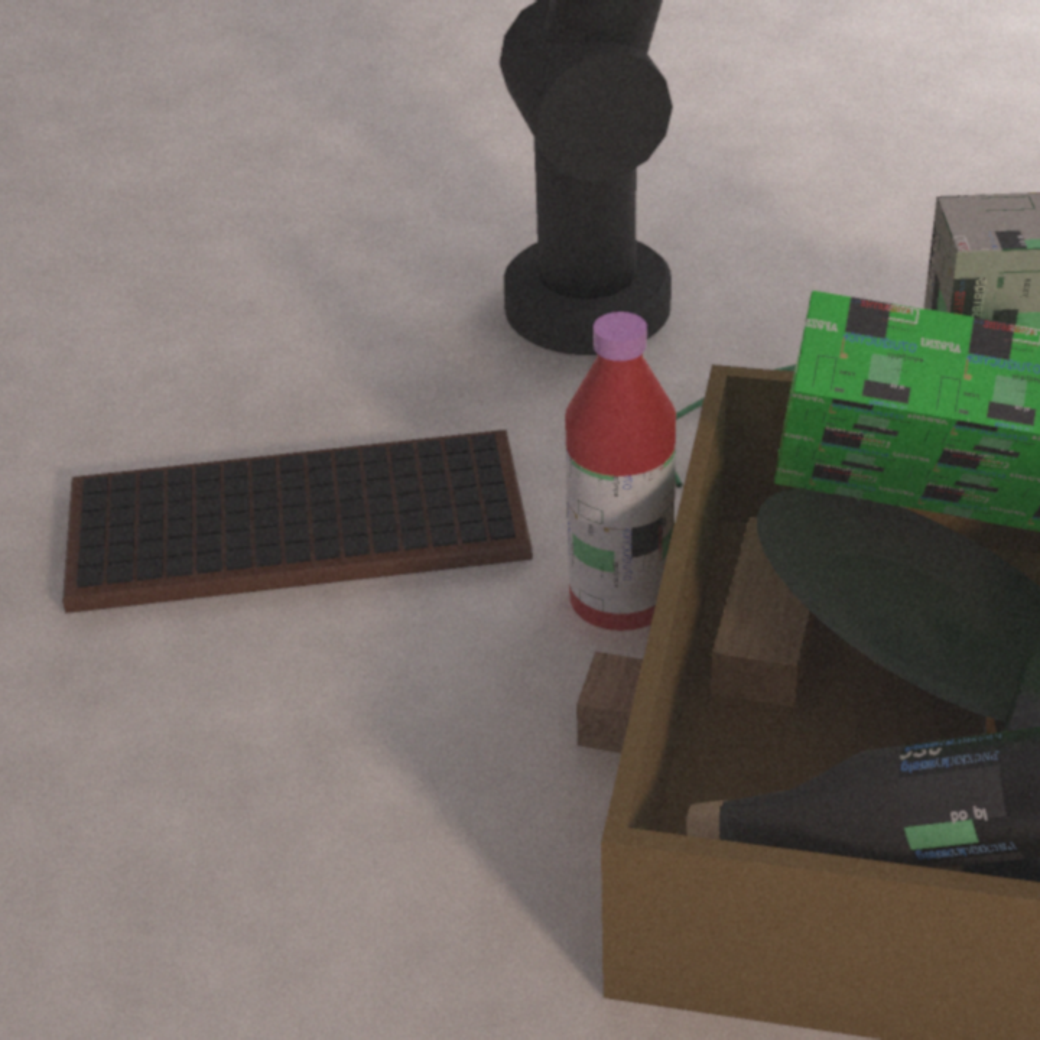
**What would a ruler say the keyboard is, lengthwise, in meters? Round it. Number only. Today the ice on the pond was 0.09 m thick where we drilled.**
0.3

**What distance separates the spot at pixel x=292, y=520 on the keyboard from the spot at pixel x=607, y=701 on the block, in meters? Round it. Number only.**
0.28

